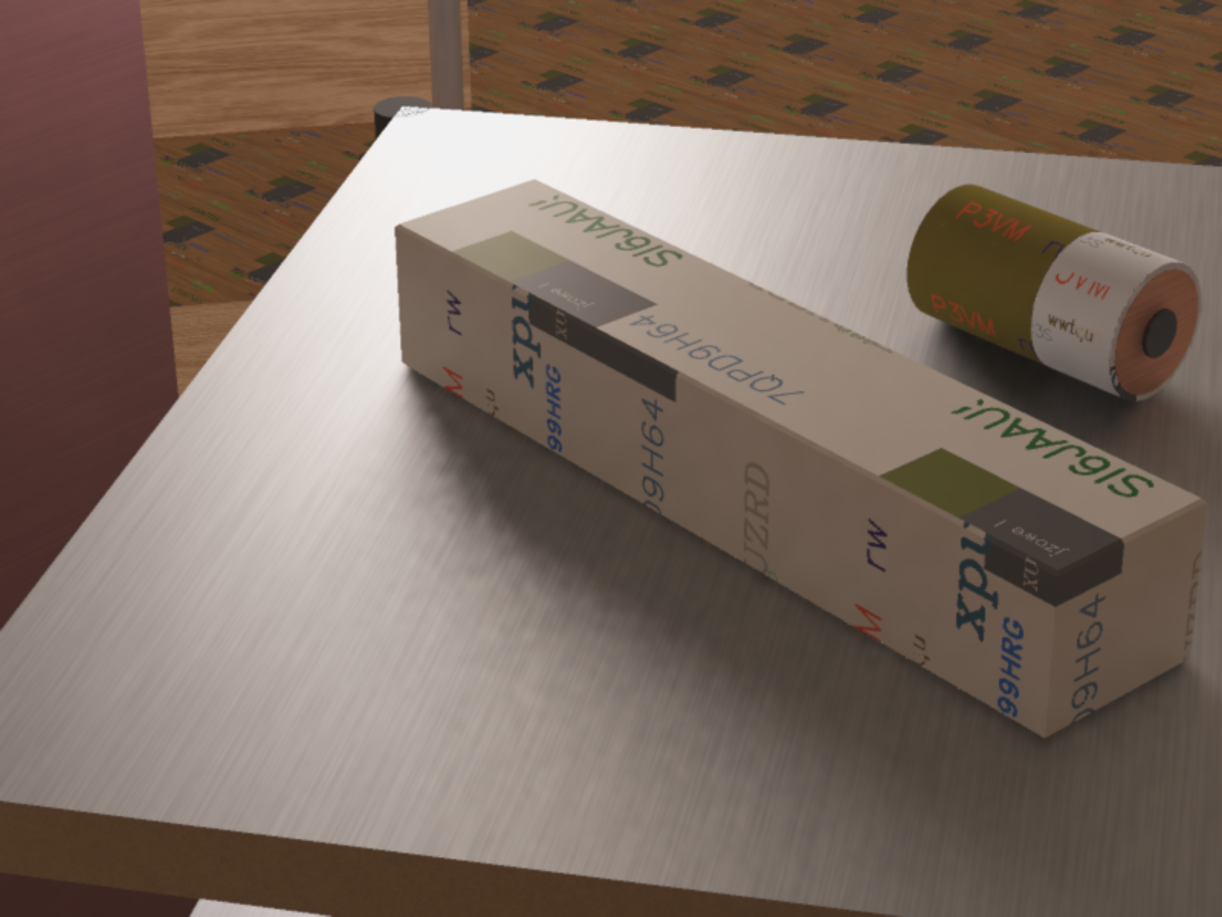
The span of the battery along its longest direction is 2.7 inches.
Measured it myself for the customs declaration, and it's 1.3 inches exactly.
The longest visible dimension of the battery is 1.3 inches.
